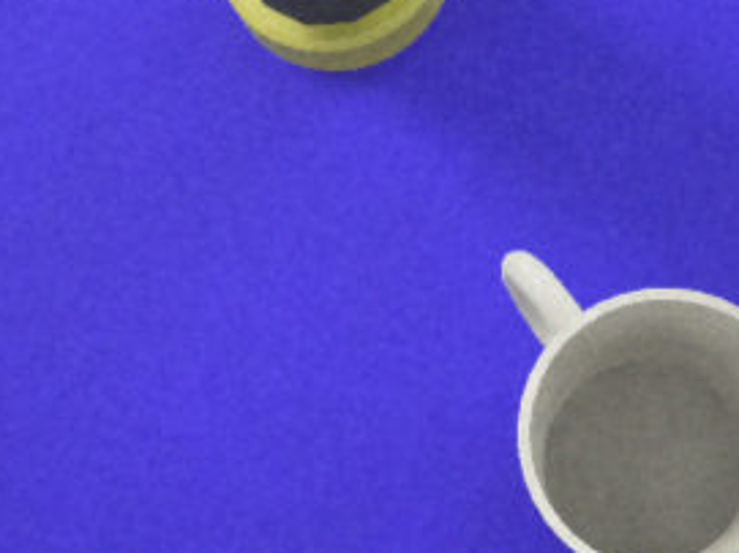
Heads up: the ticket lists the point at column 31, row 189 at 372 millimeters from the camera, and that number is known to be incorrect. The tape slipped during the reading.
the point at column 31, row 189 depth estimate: 451 millimeters.
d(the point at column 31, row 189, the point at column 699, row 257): 262 millimeters.
